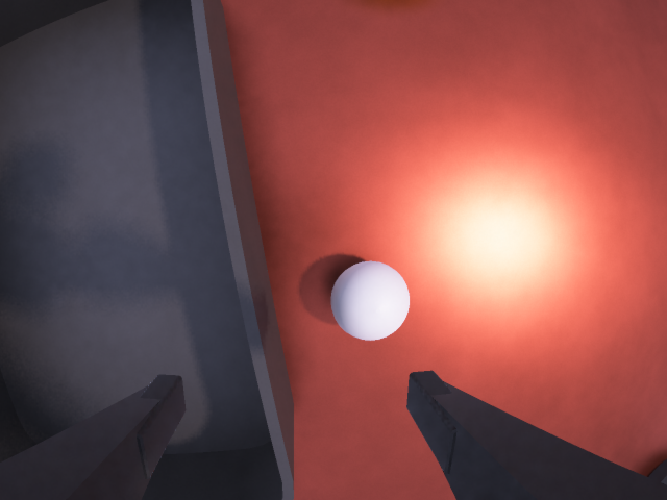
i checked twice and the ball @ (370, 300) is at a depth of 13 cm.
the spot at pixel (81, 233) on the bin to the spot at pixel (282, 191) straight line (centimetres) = 9
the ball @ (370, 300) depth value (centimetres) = 13
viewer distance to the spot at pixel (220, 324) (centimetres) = 15
